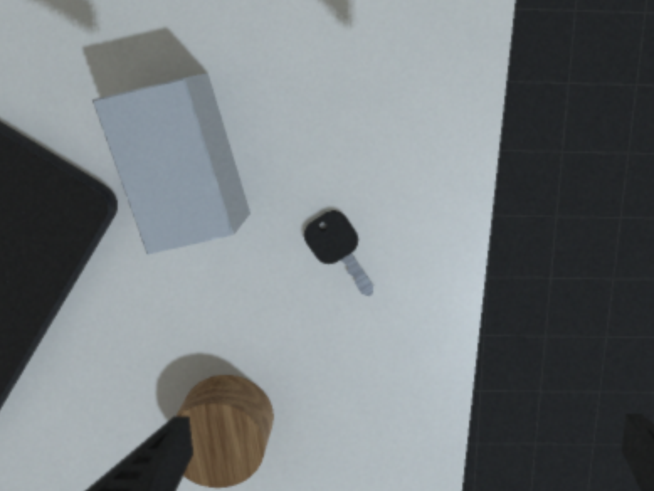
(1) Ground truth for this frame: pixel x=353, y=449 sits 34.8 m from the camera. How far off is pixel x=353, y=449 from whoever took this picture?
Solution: About 34.8 centimeters, going by the photo. Is 34.8 m a typo?
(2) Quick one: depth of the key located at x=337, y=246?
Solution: Around 31.3 centimeters
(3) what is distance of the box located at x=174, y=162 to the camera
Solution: Around 27.3 centimeters
